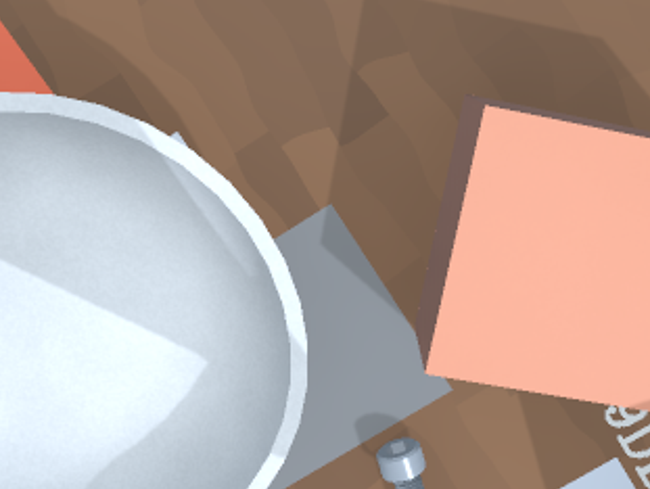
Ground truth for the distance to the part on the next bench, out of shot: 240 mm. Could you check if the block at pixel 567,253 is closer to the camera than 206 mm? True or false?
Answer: True
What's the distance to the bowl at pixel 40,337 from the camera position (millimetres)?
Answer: 175
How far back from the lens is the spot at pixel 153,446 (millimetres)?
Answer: 179
